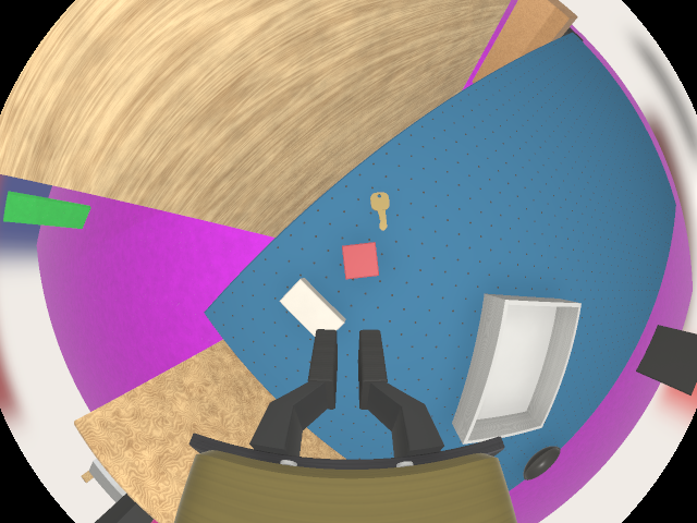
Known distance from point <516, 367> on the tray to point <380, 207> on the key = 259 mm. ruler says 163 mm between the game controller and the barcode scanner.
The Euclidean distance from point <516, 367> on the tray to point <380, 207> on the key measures 259 mm.
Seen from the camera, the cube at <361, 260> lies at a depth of 206 mm.
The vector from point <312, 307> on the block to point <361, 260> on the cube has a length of 67 mm.
